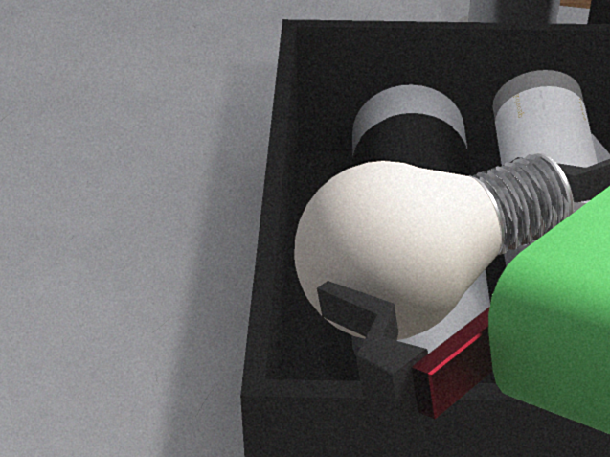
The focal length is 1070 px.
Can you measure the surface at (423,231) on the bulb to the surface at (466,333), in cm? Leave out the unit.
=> 4.2
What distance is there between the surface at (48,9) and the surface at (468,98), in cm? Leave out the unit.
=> 48.9
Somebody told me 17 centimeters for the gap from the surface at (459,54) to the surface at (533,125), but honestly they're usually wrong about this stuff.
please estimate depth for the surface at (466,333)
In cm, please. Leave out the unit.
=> 25.1
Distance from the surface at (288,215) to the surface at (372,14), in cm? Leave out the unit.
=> 41.7
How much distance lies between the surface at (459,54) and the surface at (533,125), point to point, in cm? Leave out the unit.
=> 18.1
